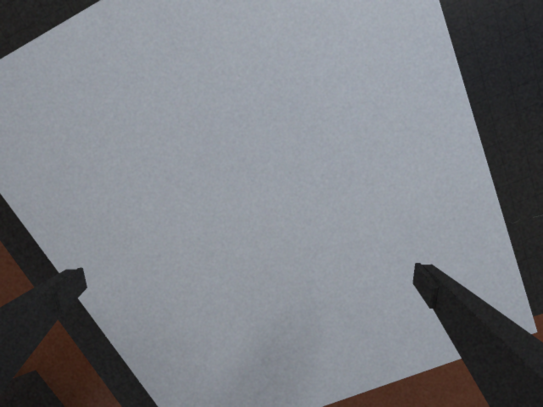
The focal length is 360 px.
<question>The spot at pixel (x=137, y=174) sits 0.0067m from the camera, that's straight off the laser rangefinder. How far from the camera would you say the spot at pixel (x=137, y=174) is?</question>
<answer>It looks closer to 0.181m, so I'd double-check that 0.0067m.</answer>
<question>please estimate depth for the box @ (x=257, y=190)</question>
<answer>0.182m</answer>
